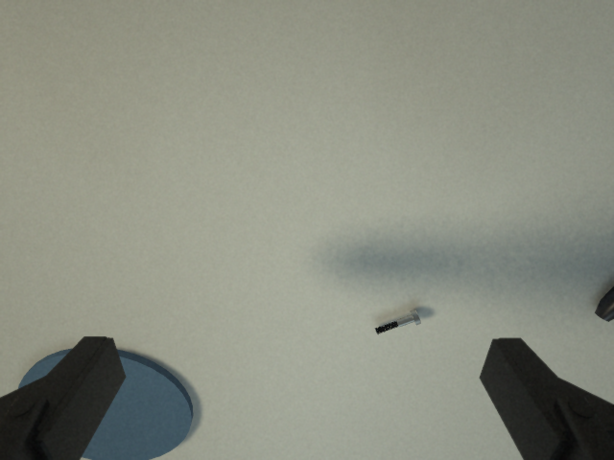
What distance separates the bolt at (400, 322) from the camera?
6.7 in, roughly.
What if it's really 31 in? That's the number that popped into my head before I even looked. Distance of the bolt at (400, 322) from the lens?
Somewhere near 6.7 in.
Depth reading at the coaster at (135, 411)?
Close to 7.6 in.
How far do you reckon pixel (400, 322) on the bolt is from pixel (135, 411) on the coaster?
Somewhere around 6.1 in.
